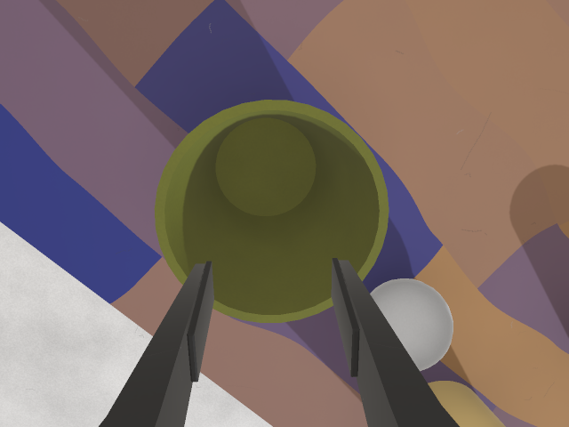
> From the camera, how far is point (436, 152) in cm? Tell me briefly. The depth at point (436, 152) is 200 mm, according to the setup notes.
No need to estimate: it's 20 centimetres.
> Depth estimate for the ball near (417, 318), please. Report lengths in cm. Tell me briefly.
Depth: 18.4 centimetres.
